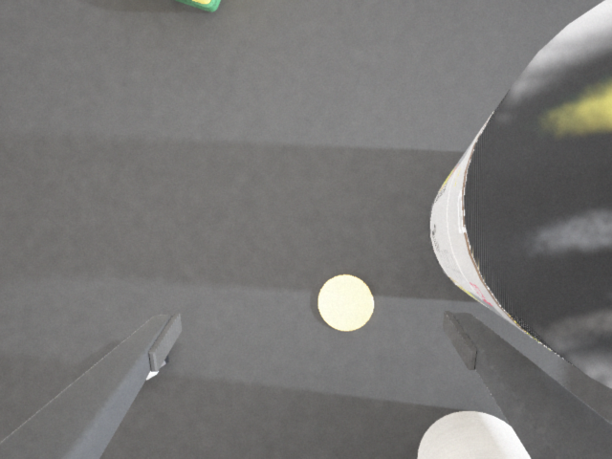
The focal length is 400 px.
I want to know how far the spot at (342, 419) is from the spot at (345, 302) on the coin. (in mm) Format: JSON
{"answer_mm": 53}
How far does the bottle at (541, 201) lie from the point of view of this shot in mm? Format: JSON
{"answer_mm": 52}
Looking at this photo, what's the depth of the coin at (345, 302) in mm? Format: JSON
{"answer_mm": 183}
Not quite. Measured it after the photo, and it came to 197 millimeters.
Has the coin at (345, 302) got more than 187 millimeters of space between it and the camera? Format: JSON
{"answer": true}
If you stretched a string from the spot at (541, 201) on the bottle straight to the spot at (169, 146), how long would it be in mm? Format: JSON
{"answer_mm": 206}
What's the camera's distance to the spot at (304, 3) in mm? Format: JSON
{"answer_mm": 211}
